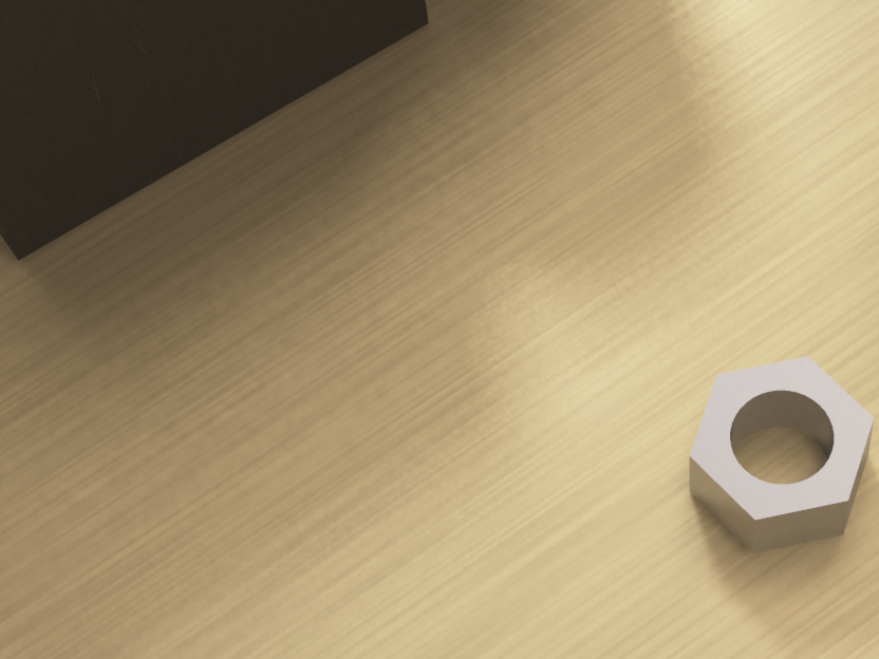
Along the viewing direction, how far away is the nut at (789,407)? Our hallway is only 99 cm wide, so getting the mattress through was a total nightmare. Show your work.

Actual size ≈ 3.3 cm
Edge pixels: (699, 429), (860, 479)
Apparent size = √((860 − 699)² + (479 − 429)²) = 169 px
Focal length ≈ 2800 px
Distance from the camera = focal length × actual size ÷ apparent size = 2800 × 3.3 ÷ 169 = 54.7 cm
